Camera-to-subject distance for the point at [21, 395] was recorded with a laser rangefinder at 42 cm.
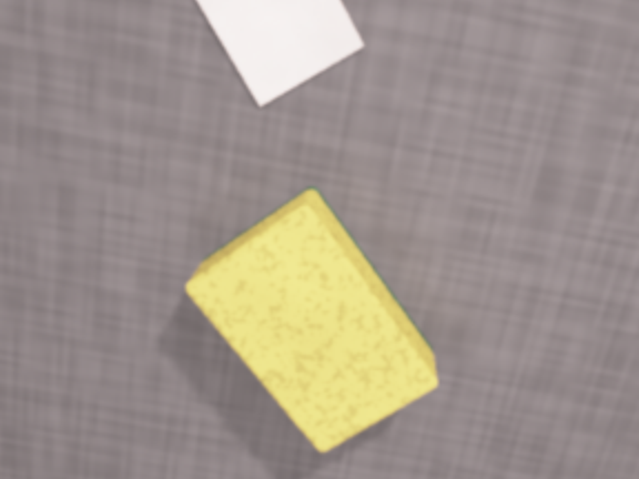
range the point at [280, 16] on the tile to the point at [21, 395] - 24.3 cm
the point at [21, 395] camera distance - 42 cm
